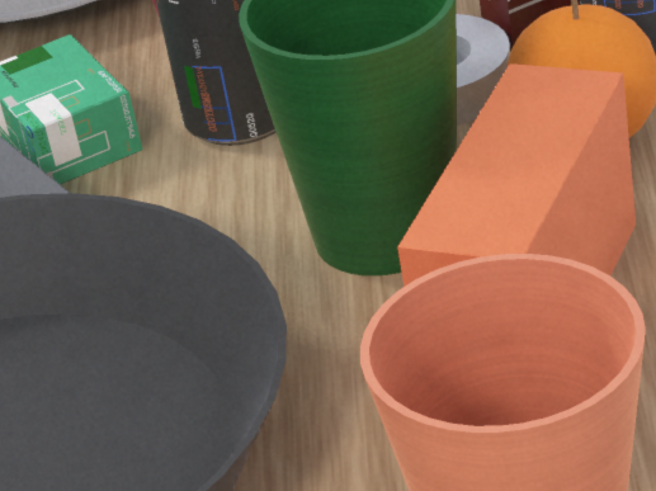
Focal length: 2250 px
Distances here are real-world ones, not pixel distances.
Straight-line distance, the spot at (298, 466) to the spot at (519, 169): 135 millimeters.
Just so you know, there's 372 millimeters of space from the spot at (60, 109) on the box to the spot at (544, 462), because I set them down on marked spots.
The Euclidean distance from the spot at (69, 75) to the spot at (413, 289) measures 316 millimeters.
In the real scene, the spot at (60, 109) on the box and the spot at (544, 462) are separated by 372 millimeters, point to point.
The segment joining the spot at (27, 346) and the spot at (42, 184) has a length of 84 millimeters.
